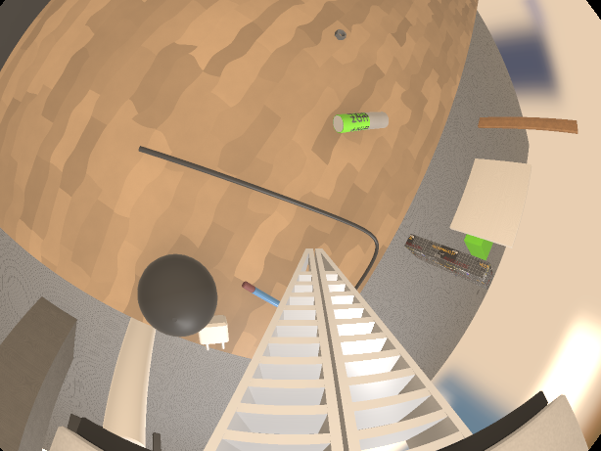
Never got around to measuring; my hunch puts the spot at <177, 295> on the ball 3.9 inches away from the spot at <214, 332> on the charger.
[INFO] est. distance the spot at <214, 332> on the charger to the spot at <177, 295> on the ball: 3.7 inches
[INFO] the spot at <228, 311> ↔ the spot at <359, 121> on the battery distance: 10.2 inches
